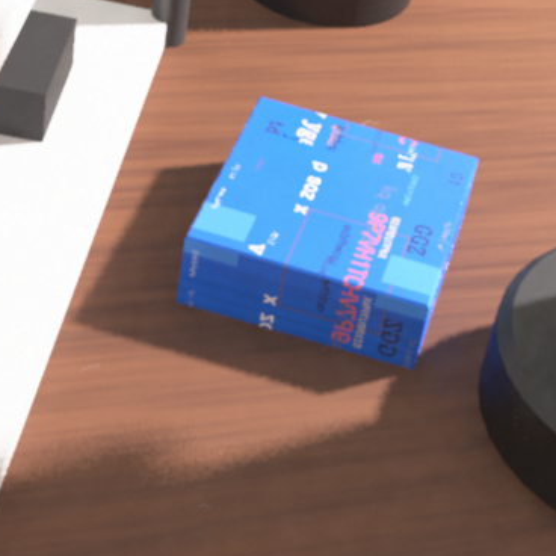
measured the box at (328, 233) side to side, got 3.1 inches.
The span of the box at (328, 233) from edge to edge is 3.1 inches.
